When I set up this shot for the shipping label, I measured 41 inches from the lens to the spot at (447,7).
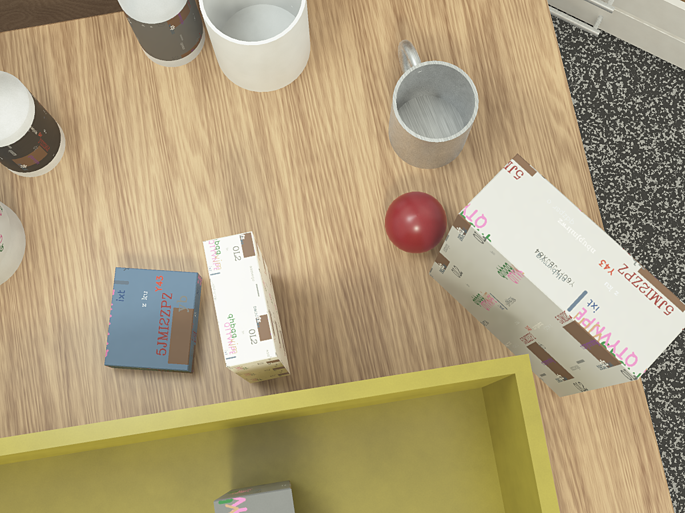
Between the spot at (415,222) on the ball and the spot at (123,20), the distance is 15.7 inches.
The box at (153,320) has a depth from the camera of 37 inches.
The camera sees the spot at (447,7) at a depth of 41 inches.
